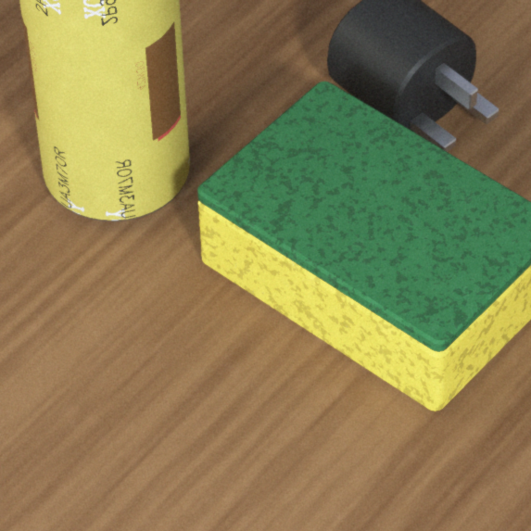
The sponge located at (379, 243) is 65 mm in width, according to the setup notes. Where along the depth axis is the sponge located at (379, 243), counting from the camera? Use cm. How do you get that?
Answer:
Physical size = 6.5 cm (given)
Opposite edges: (315, 334), (437, 147)
Apparent size = √((437 − 315)² + (334 − 147)²) = 223 px
Focal length ≈ 2410 px
Depth = focal length × physical size / apparent size = 2410 × 6.5 / 223 = 70.2 cm
